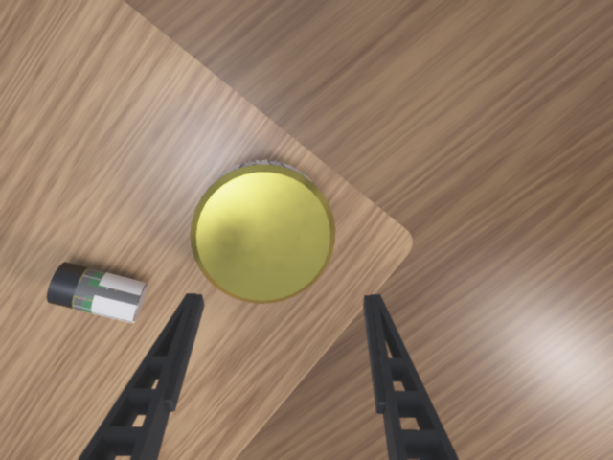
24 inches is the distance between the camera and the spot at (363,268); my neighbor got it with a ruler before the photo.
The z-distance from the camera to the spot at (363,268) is 24 inches.
